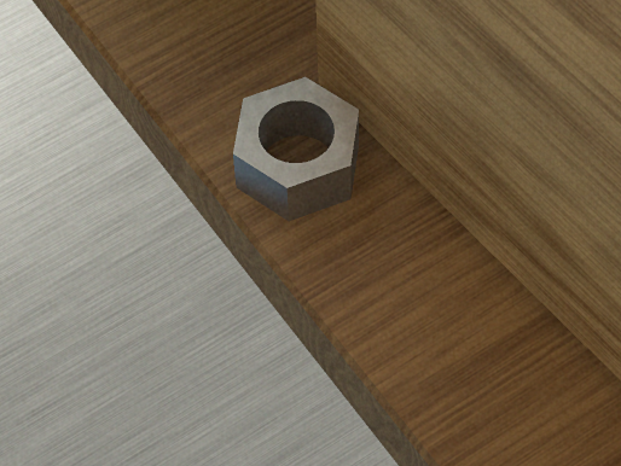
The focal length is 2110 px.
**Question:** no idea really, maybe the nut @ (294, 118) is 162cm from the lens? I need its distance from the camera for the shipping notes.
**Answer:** Approximately 70.4cm

